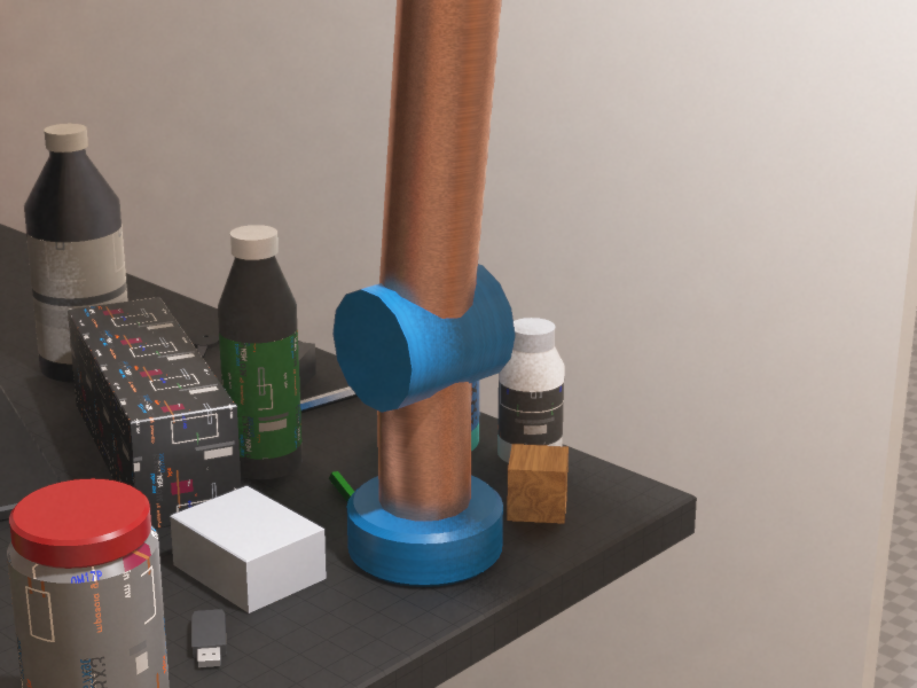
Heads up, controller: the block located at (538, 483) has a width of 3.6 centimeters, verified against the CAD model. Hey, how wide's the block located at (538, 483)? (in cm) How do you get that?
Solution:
True size ≈ 3.6 cm (from the question)
So the width is 3.6 cm.
